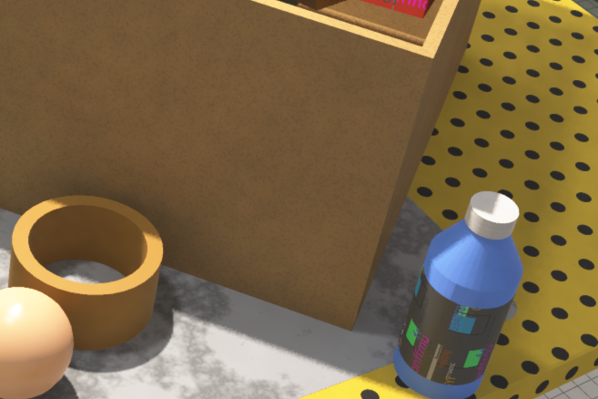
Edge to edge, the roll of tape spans 9.4 centimetres.
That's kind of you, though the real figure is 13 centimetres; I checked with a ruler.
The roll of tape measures 13 centimetres across.
